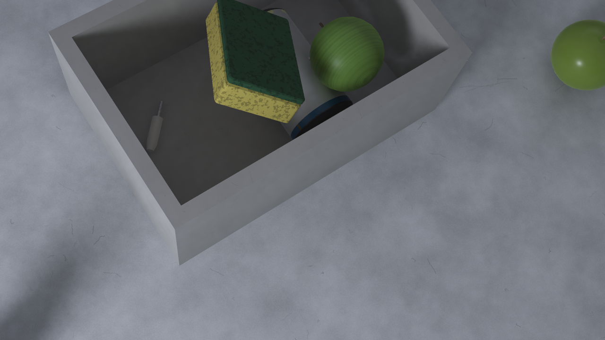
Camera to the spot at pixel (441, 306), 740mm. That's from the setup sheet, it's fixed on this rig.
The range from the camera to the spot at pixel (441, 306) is 740mm.
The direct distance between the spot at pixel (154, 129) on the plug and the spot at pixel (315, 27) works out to 201mm.
